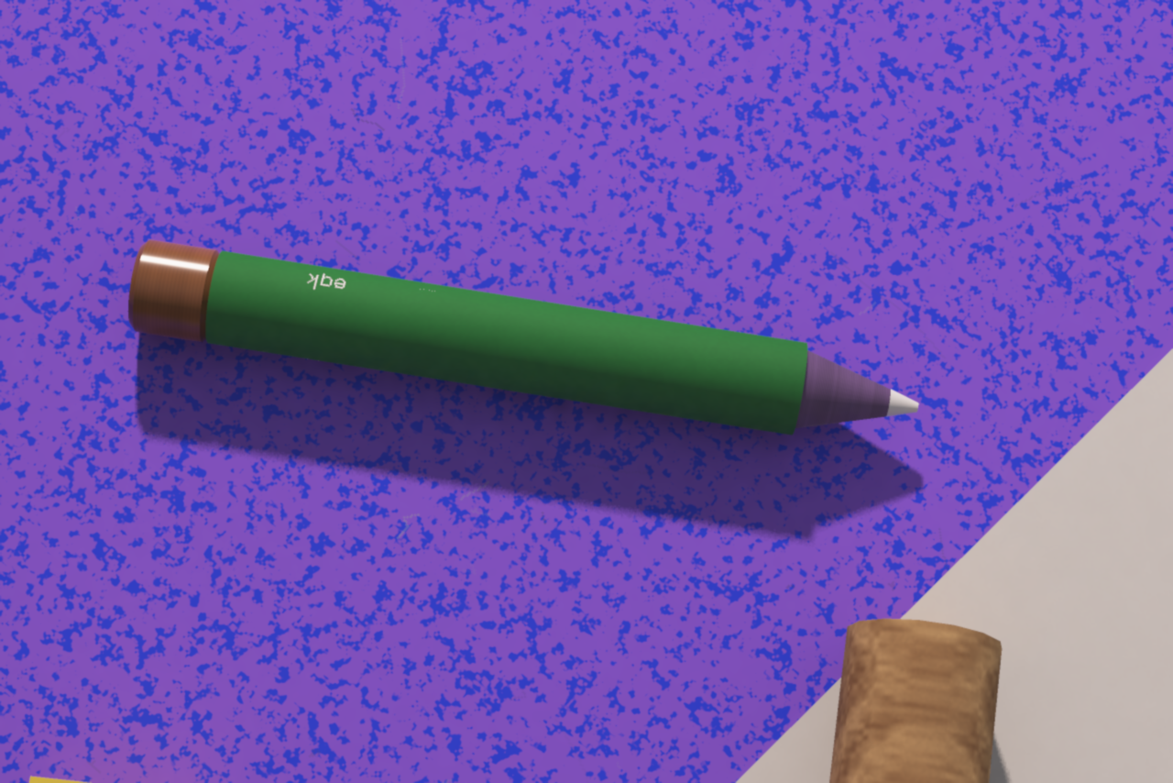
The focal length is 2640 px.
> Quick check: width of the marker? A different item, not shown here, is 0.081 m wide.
approximately 0.015 m
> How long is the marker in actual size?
approximately 0.131 m
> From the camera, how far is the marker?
approximately 0.431 m
